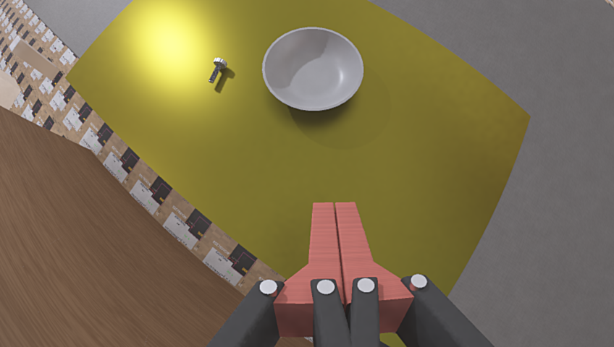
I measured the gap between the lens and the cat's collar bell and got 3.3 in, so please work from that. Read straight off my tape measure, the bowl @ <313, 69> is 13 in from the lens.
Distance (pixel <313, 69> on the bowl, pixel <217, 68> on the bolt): 5 in.
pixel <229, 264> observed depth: 38 in.
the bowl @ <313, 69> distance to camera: 13 in.
